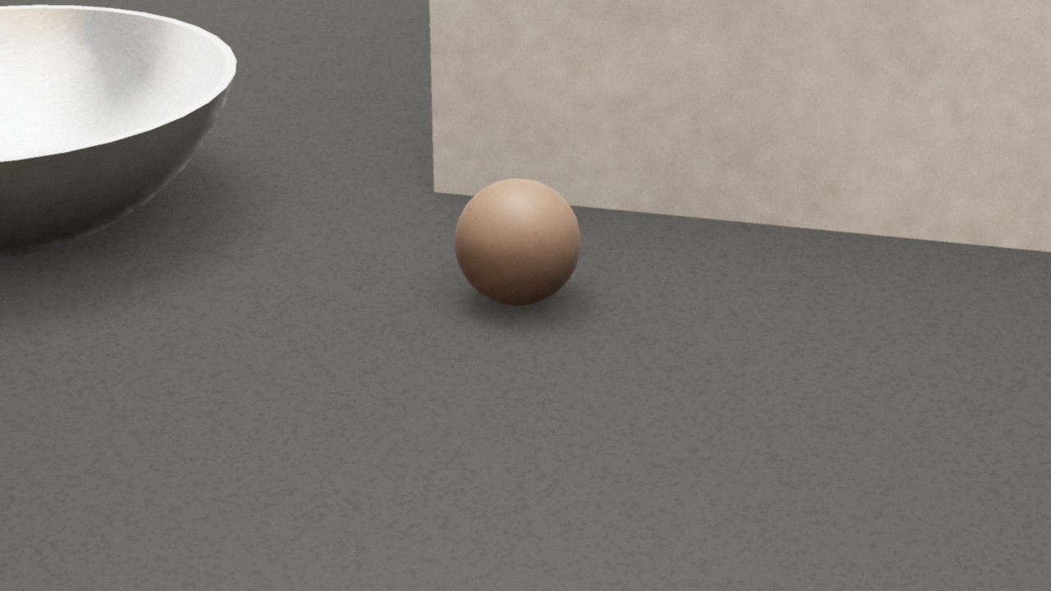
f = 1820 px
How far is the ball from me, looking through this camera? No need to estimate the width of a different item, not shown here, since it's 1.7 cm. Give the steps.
Physical size ≈ 3.6 cm
Edge pixels: (455, 242), (580, 242)
Size in pixels = 580 - 455 = 125 px
Distance = focal length × physical size / size in pixels = 1820 × 3.6 / 125 = 52.4 cm
